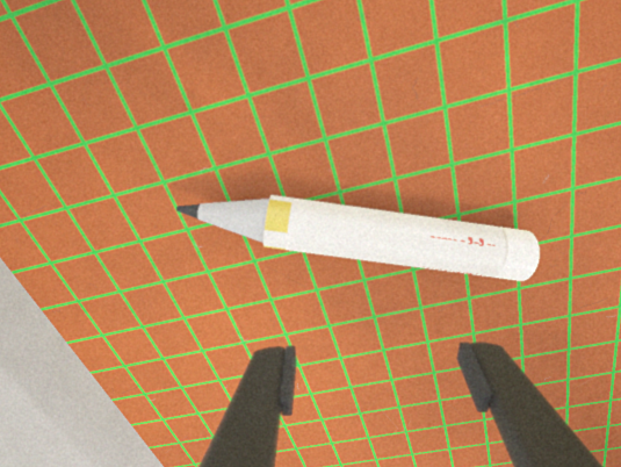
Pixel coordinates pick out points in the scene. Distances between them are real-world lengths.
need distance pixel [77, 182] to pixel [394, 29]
121 mm

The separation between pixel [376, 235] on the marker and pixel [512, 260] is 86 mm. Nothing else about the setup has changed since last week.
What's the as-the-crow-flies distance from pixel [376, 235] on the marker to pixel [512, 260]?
86 mm

